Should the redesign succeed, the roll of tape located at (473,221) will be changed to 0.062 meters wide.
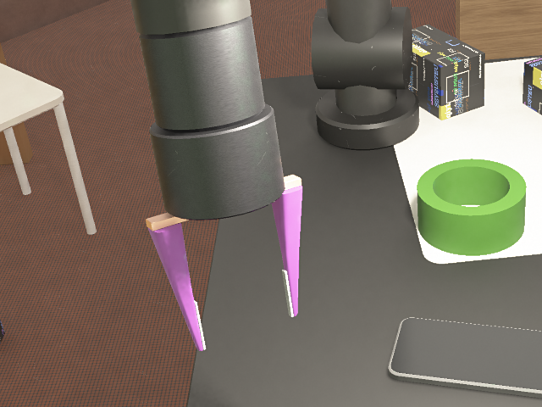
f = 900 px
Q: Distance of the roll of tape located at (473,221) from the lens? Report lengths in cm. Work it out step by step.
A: Real size ≈ 10.4 cm
Endpoints: (417, 207), (525, 207)
Size in pixels = 525 − 417 = 108 px
Distance = focal length × real size ÷ size in pixels = 900 × 10.4 ÷ 108 = 86.7 cm
